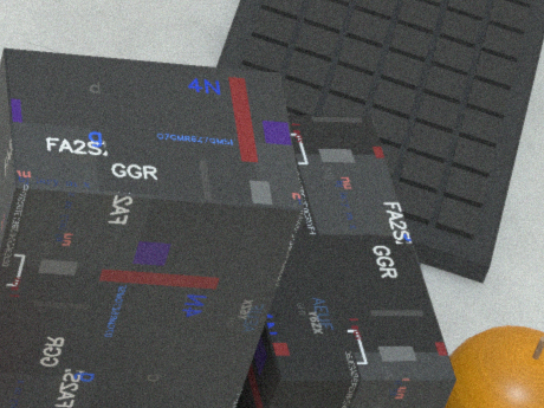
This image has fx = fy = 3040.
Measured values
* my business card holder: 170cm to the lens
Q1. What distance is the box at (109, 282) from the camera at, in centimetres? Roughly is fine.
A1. about 101cm

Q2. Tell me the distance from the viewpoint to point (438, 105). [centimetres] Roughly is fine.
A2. about 127cm

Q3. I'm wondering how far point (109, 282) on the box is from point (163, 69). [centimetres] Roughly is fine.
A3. about 8cm

